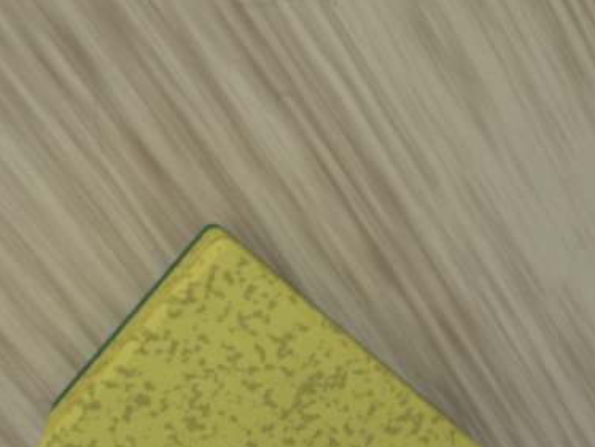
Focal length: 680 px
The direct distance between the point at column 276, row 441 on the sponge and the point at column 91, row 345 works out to 4.8 centimetres.
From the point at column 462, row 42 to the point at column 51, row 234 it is 10.4 centimetres.
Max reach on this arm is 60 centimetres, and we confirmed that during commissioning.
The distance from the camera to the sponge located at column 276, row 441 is 13.9 centimetres.
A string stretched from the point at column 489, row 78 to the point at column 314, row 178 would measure 4.9 centimetres.
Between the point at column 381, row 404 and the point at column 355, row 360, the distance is 1.2 centimetres.
